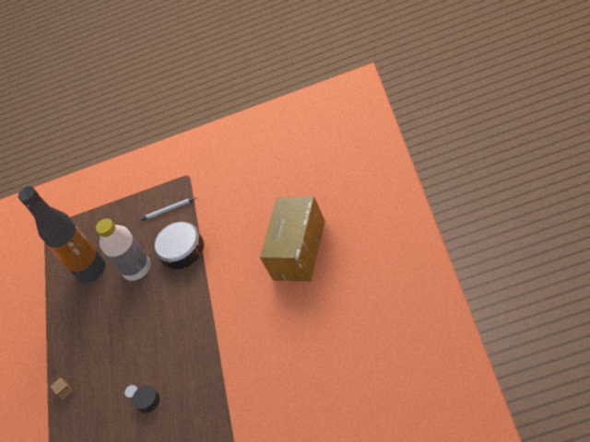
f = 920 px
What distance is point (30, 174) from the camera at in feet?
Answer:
approx. 10 feet
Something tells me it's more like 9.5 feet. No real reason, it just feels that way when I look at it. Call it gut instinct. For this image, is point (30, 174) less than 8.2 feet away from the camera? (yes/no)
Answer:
no
